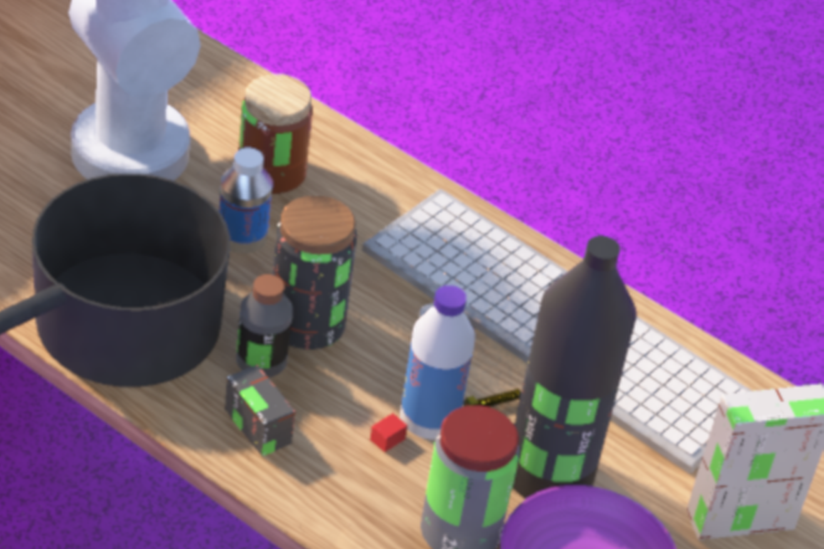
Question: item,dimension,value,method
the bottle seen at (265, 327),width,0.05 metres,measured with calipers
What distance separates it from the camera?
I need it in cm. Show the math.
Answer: True span = 5.0 cm, as given
Edge pixels: (240, 323), (290, 328)
Apparent span = √((290 - 240)² + (328 - 323)²) = 50 px
Focal length ≈ 2280 px
Distance from the camera = focal length · true span / apparent span = 2280 · 5.0 / 50 = 228.0 cm
